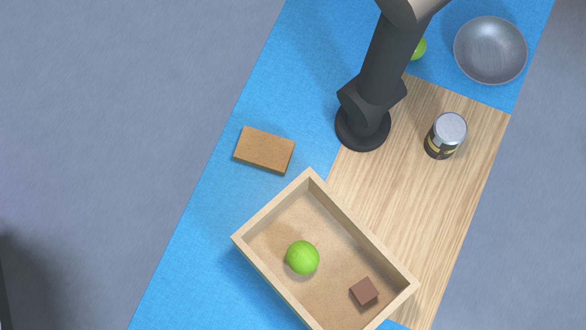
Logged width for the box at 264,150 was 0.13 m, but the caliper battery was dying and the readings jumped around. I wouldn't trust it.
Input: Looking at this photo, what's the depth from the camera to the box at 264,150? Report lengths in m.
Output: 1.53 m
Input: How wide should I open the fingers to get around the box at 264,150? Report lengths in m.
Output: 0.08 m
